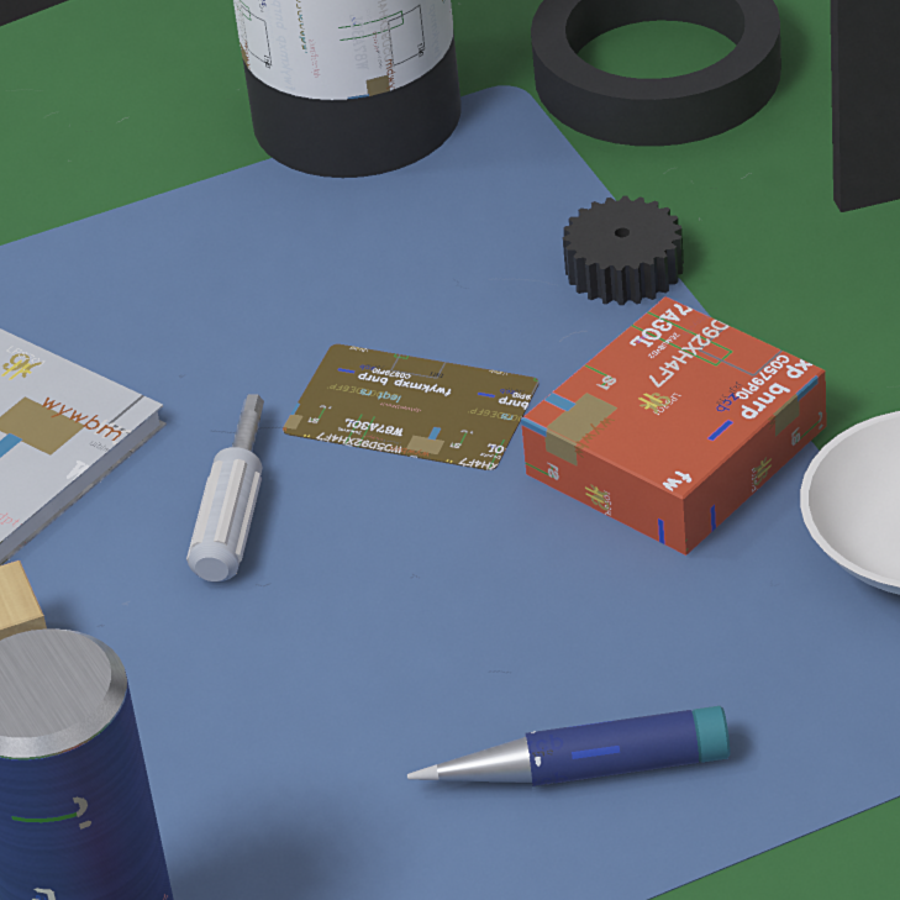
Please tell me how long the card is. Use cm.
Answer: 8.5
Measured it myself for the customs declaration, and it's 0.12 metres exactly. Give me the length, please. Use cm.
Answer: 12
